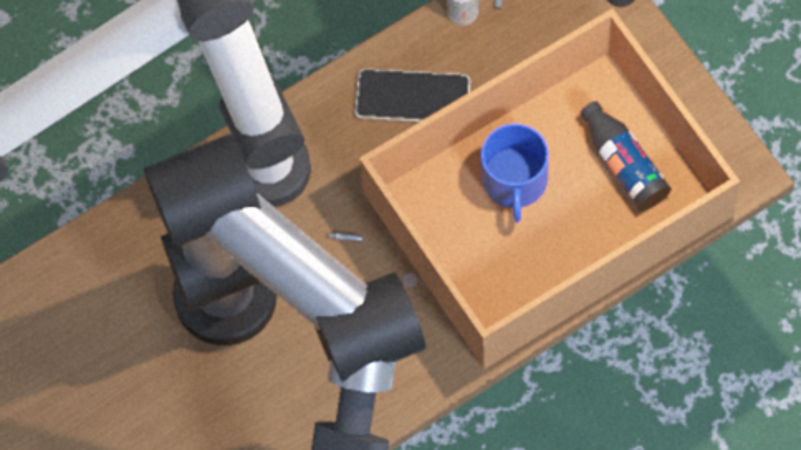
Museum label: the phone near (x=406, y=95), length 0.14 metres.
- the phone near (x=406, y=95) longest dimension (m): 0.14
